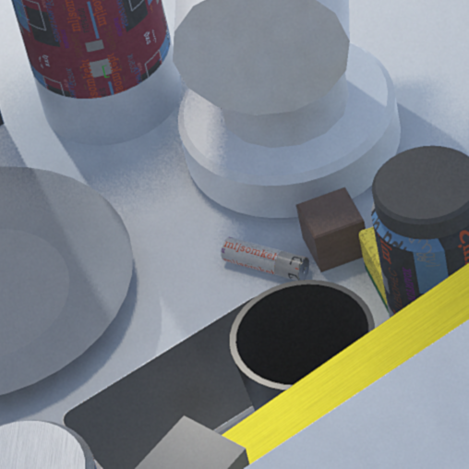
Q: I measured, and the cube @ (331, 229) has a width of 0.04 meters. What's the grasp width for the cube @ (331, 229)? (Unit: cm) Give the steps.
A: Physical span = 4.0 cm (your figure)
There's nothing to calculate: the width is 4.0 cm.
